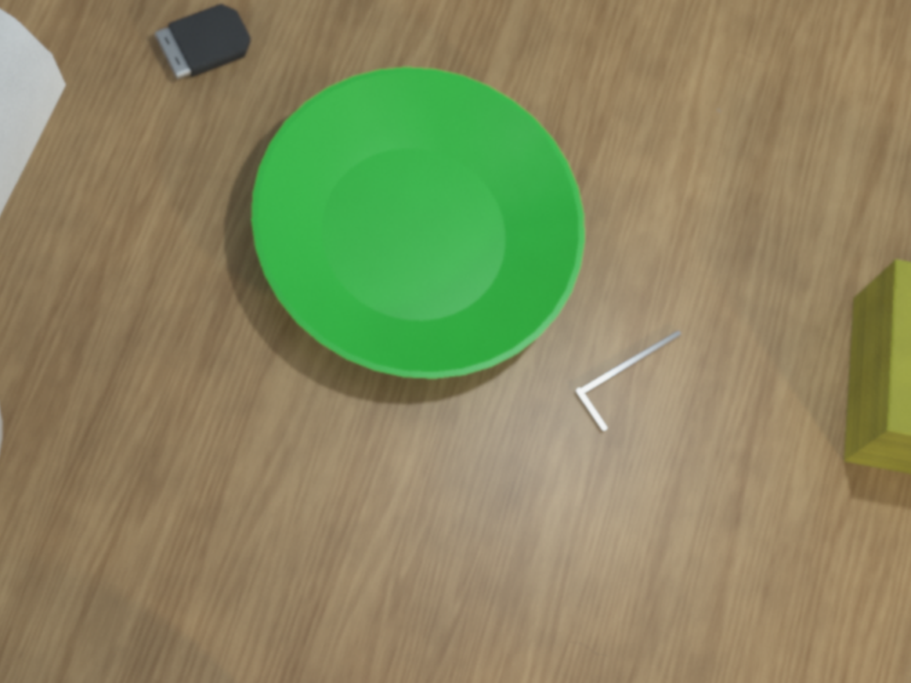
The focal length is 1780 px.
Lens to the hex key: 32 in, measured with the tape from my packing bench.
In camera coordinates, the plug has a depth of 33.2 in.
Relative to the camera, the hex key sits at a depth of 32 in.
